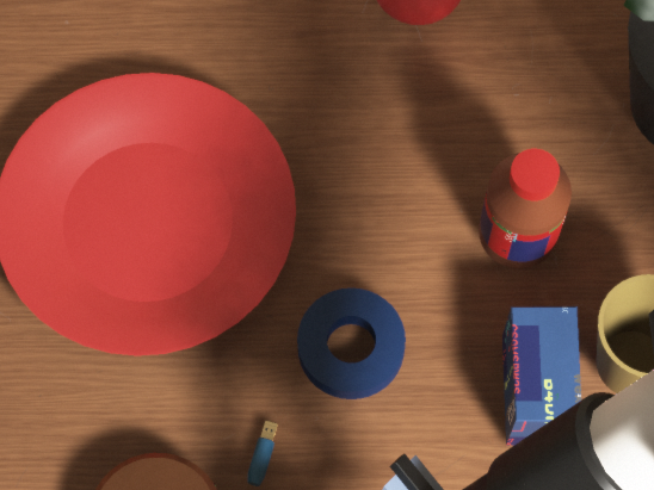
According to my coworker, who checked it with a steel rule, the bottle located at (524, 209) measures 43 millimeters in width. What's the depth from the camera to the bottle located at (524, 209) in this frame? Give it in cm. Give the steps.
Actual size = 4.3 cm (as stated)
Edges: (484, 198), (563, 218)
Size in pixels = √((563 - 484)² + (218 - 198)²) = 81 px
Focal length ≈ 1850 px
Distance = focal length × actual size / size in pixels = 1850 × 4.3 / 81 = 98.2 cm
